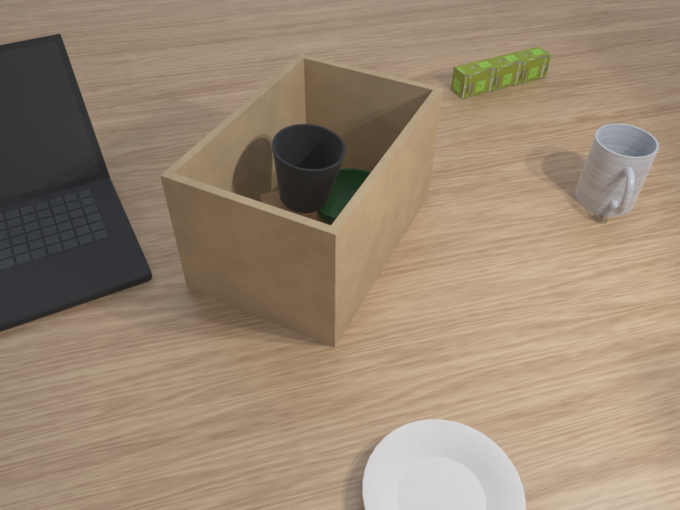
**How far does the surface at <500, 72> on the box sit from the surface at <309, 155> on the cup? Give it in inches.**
18.7

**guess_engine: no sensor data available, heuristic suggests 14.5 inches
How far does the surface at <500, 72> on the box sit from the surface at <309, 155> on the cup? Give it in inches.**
18.7

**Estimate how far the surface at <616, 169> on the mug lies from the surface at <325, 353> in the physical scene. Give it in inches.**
17.7

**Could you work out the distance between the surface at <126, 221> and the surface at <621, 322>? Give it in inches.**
24.8

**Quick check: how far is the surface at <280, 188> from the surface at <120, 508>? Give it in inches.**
15.1

